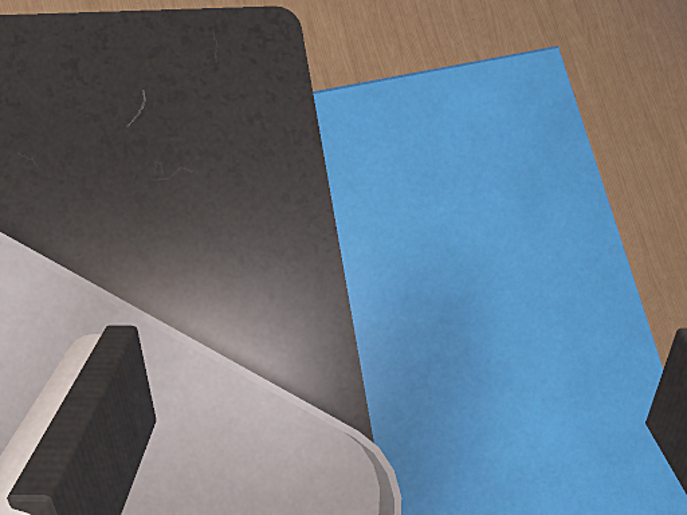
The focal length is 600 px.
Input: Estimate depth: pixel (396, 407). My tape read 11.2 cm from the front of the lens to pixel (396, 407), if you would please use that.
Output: Based on your figure, 11.2 cm.
